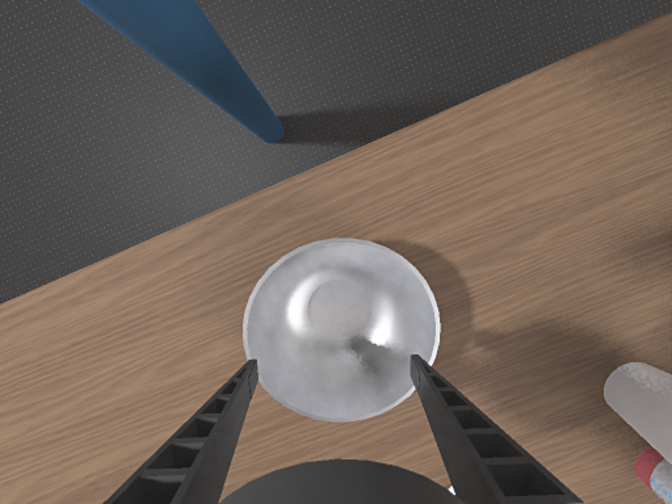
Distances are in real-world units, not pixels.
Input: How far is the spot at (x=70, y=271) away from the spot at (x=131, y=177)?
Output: Roughly 444 millimetres
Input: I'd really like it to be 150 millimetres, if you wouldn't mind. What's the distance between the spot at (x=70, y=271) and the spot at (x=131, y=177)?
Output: Roughly 444 millimetres
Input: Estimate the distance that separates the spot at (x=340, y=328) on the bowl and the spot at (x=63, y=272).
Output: Roughly 1412 millimetres
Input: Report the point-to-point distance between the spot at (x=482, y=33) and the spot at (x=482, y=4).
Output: Roughly 88 millimetres
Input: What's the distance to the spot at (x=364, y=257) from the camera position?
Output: Roughly 236 millimetres
